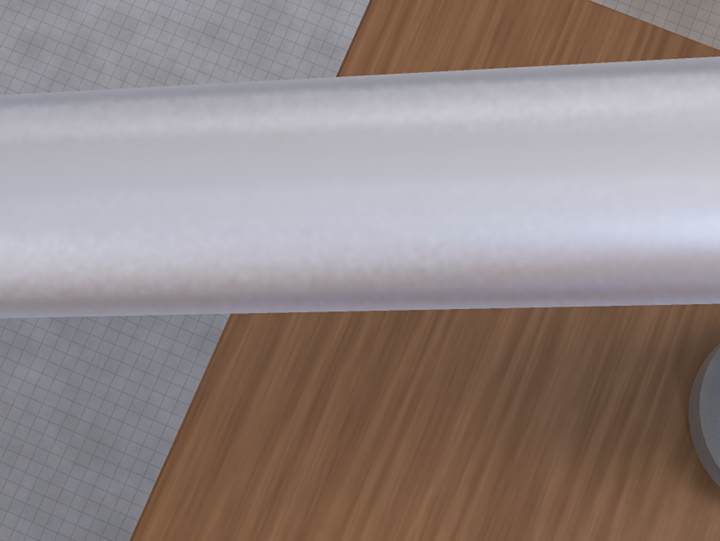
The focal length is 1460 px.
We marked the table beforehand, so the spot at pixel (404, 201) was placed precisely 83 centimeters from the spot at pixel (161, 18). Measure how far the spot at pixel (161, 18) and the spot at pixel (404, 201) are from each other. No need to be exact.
83 centimeters

